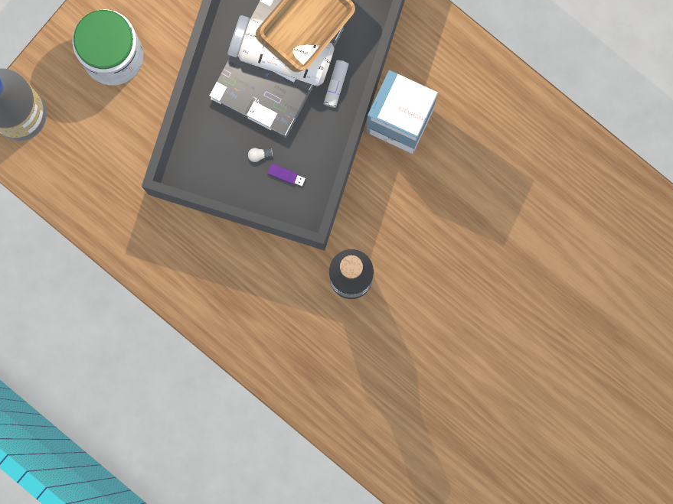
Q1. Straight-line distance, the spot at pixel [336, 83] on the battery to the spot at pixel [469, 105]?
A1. 0.19 meters

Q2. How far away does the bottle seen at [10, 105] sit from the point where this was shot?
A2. 3.41 meters

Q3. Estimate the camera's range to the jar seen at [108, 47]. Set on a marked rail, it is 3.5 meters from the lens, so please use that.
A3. 3.5 meters

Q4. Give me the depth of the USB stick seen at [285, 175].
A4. 3.63 meters

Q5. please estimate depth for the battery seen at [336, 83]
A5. 3.63 meters

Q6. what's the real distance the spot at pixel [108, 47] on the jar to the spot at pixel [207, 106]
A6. 0.21 meters

